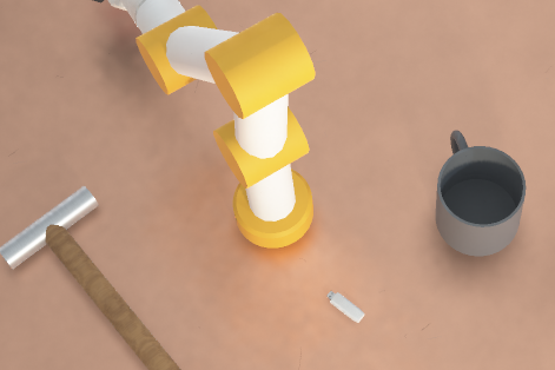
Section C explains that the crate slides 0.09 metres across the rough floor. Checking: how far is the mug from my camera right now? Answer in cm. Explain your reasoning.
Actual size ≈ 9.6 cm
Endpoints: (437, 186), (522, 207)
Apparent size = √((522 - 437)² + (207 - 186)²) = 88 px
Focal length ≈ 1360 px
Depth = focal length × actual size / apparent size = 1360 × 9.6 / 88 = 148.4 cm
